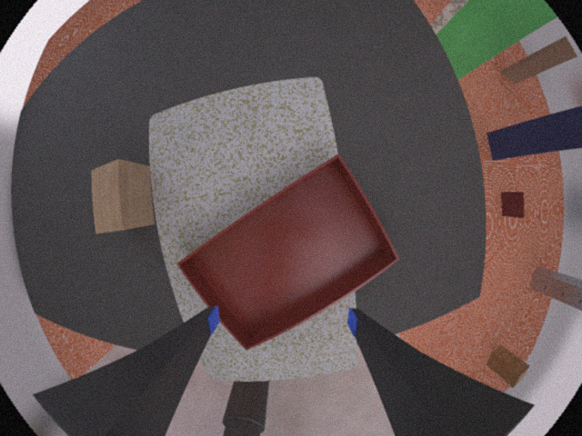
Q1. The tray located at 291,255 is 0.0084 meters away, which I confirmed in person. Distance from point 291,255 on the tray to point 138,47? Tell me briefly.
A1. About 0.47 meters.

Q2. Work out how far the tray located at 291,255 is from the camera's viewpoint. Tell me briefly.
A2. Roughly 0.251 meters. The 0.0084 meters figure must have the wrong number or unit.

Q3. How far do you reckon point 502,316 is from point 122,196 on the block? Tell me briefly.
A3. It's about 3.007 meters.

